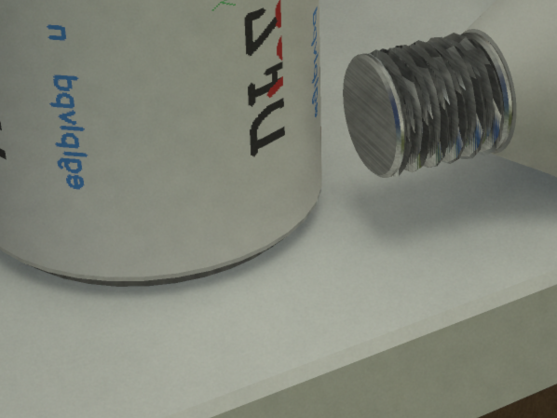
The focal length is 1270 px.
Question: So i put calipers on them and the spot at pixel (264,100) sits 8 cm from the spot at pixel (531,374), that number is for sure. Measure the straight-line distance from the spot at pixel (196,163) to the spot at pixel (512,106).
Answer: 6.4 cm

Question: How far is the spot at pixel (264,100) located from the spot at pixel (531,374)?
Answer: 8 cm

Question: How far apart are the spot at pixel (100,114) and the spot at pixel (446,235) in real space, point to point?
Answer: 7.9 cm

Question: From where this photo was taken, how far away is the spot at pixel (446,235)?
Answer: 26.5 cm

